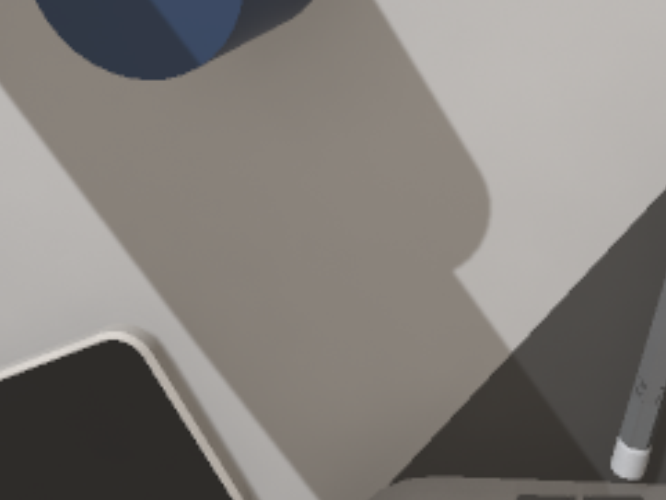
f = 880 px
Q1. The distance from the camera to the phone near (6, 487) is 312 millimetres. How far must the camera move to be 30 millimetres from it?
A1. 282 millimetres.

